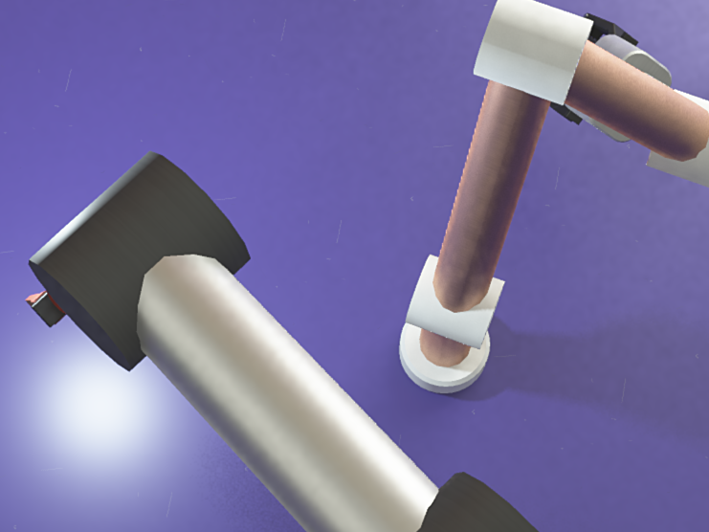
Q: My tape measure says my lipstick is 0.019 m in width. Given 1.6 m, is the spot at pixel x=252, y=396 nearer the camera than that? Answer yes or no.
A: yes
